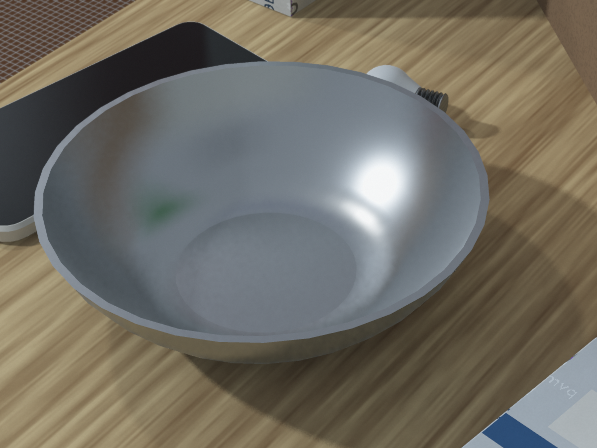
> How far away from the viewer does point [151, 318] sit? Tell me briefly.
Somewhere near 0.473 meters.
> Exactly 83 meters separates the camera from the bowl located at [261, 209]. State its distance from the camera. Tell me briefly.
83 meters can't be right. It looks like about 0.528 meters.
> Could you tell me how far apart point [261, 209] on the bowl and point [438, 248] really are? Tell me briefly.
Approximately 0.081 meters.
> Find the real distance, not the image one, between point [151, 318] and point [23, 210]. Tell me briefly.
Roughly 0.085 meters.
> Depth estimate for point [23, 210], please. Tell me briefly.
The depth is 0.525 meters.
